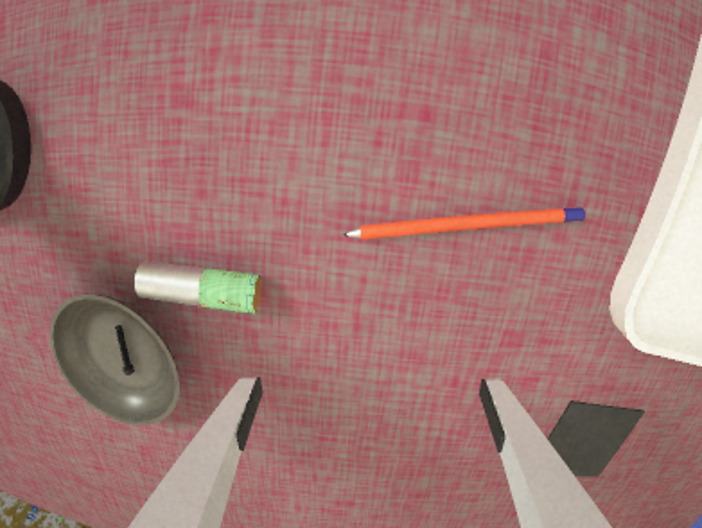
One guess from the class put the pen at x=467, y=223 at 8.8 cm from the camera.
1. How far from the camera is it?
20.9 cm
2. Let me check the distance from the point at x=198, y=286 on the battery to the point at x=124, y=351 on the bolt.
8.6 cm
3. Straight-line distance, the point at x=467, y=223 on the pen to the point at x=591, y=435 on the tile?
20.2 cm
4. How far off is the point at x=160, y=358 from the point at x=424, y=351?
16.7 cm
